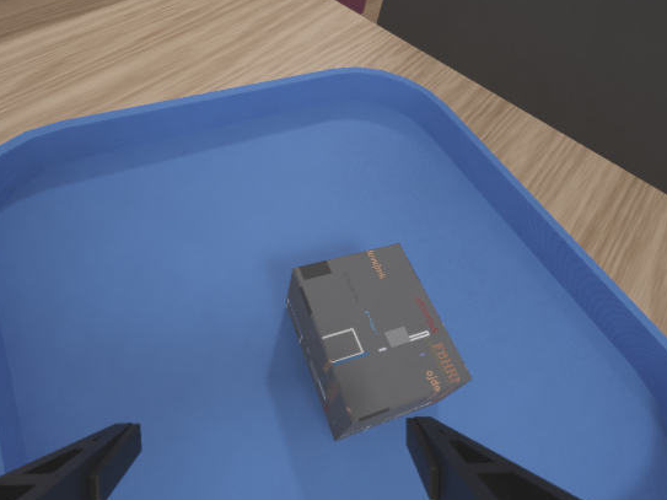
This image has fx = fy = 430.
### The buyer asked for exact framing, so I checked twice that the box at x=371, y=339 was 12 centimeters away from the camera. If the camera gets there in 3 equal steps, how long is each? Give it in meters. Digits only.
0.04

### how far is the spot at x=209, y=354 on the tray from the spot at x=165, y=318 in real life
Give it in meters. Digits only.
0.019

